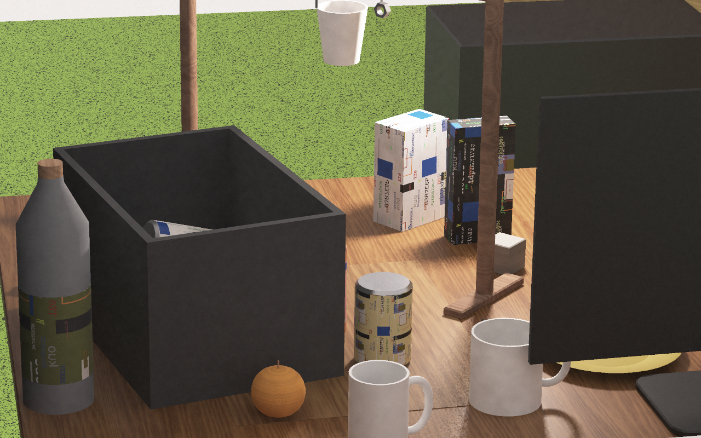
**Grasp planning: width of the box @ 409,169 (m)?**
About 0.11 meters

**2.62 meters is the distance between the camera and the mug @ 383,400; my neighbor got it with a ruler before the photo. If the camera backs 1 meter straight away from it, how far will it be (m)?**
3.62 meters

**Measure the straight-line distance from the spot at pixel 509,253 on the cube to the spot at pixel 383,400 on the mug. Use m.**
About 0.64 meters

